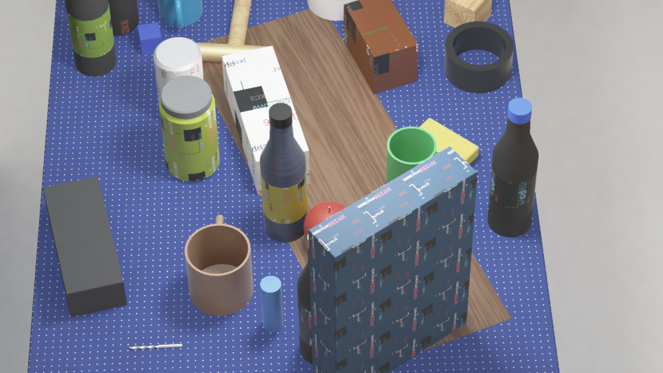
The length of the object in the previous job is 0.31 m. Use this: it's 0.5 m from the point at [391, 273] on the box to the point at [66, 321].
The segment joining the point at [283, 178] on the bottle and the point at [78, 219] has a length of 0.3 m.
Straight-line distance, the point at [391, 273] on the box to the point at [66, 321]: 0.5 m.
